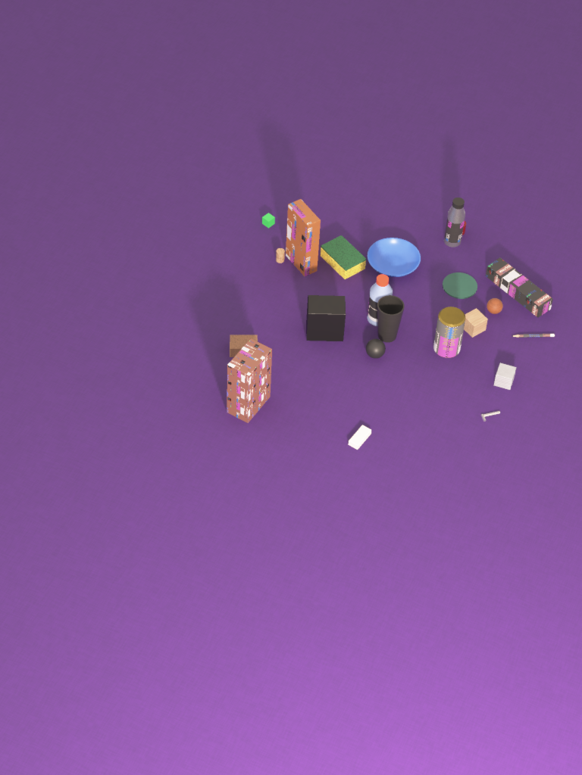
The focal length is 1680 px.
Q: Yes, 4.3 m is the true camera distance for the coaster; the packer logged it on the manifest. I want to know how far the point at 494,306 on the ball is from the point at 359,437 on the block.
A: 0.54 m.
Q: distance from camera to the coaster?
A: 4.3 m.
